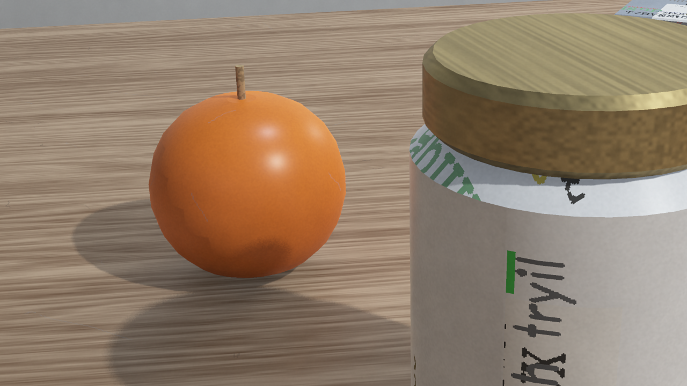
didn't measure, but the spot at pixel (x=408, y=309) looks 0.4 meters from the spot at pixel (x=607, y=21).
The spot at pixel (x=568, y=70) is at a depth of 0.18 meters.
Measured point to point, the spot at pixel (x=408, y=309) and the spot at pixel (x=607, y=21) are 0.12 meters apart.
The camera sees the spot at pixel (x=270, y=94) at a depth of 0.32 meters.
